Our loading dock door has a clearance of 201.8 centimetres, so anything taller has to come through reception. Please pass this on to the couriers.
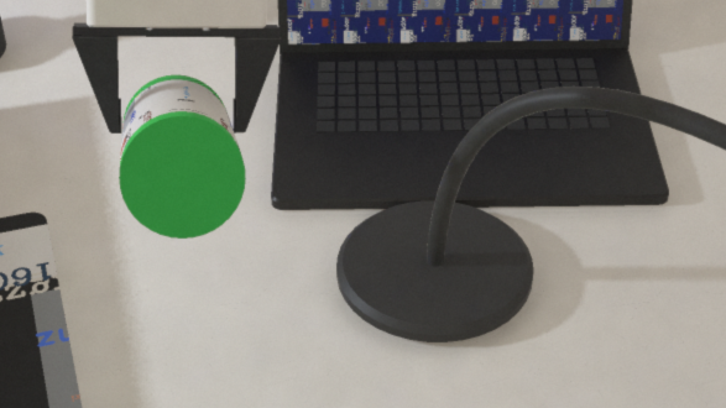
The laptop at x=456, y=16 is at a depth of 129.6 centimetres.
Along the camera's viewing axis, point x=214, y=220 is 75.6 centimetres out.
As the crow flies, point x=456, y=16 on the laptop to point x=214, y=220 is 59.8 centimetres.
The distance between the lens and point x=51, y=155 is 120.9 centimetres.
